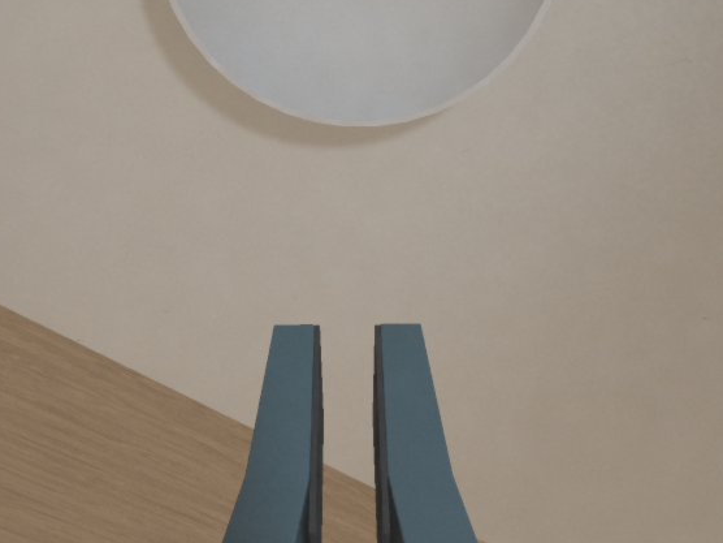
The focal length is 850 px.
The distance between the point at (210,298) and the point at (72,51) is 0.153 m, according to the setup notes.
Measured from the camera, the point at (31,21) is 0.337 m away.
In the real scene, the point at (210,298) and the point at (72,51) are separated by 0.153 m, point to point.
